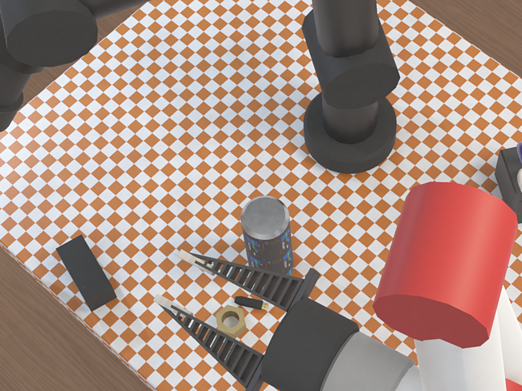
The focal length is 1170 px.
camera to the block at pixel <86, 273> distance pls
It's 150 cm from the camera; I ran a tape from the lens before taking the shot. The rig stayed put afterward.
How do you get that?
Distance from the camera ≈ 150.0 cm, as given
There's nothing to calculate: the depth is 150.0 cm.
